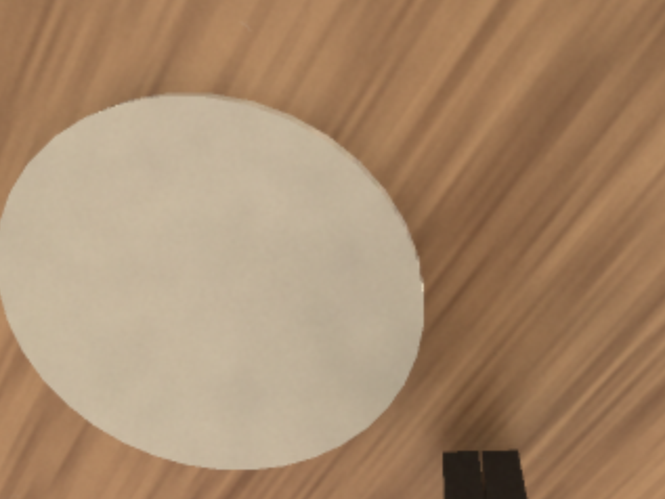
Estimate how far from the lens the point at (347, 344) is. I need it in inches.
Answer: I'd estimate 6.1 in.
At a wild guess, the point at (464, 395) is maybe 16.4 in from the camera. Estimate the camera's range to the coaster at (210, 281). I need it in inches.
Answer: Maybe 6 in.
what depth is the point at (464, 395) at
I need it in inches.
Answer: It's roughly 6.3 in from the lens.
